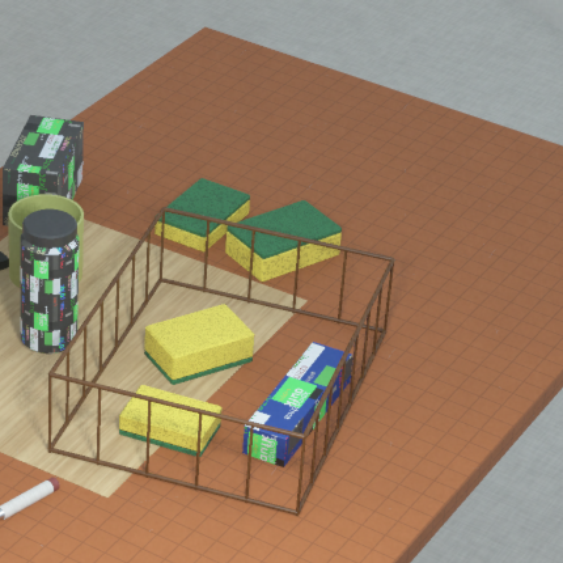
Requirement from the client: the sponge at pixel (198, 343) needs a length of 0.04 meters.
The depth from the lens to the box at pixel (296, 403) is 2.17 meters.
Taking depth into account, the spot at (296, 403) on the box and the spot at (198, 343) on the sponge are 0.14 meters apart.
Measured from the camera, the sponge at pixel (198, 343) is 2.25 meters away.
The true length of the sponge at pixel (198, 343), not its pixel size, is 0.11 meters.
